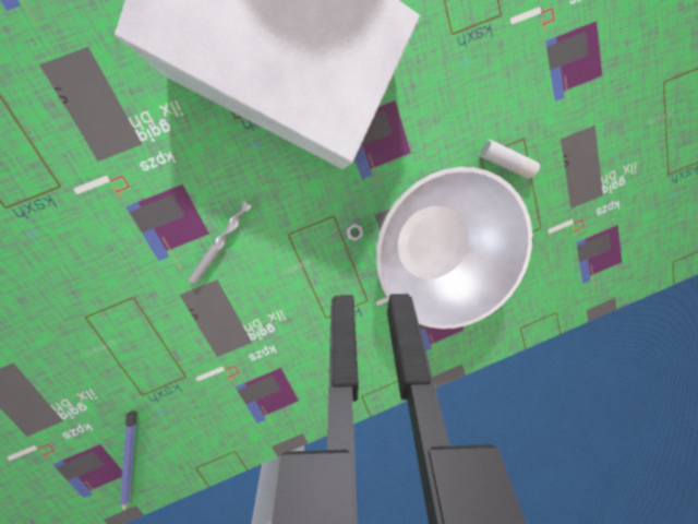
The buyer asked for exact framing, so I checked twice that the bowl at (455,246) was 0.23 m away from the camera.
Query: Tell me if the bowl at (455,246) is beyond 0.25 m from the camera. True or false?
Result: false
